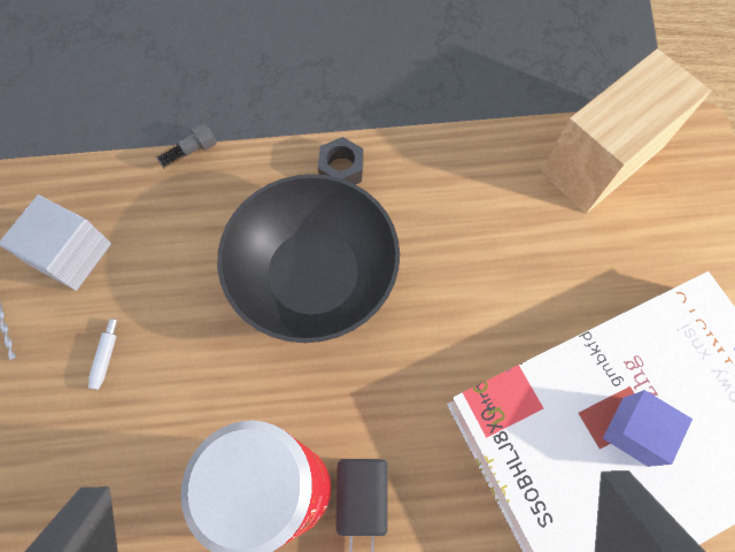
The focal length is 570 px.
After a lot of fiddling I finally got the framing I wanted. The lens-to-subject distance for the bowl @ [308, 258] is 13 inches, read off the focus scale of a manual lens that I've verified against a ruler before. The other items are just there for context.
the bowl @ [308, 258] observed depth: 13 inches
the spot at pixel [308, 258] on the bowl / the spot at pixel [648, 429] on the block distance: 7.6 inches
